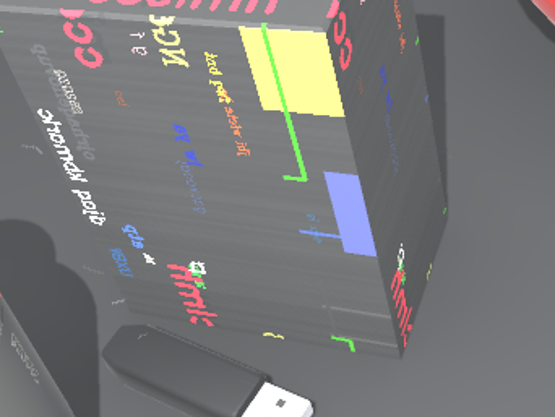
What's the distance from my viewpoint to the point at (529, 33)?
About 34.5cm
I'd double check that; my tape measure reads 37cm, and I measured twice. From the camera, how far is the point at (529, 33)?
37cm
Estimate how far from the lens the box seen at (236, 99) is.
About 24.9cm
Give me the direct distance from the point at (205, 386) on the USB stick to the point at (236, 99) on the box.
About 8.1cm
